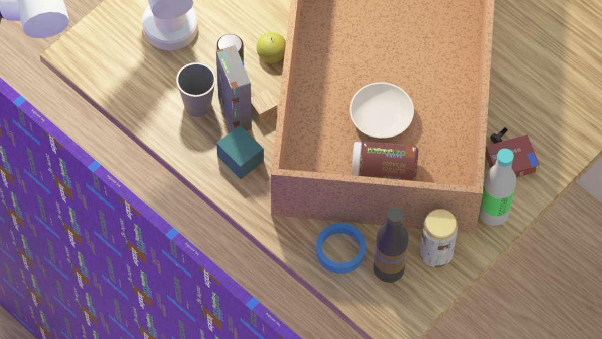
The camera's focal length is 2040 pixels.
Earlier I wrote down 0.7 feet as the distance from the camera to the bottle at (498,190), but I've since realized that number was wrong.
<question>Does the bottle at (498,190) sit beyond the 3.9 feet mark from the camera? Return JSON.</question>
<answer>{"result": true}</answer>
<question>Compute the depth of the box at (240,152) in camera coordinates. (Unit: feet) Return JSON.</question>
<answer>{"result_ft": 13.1}</answer>
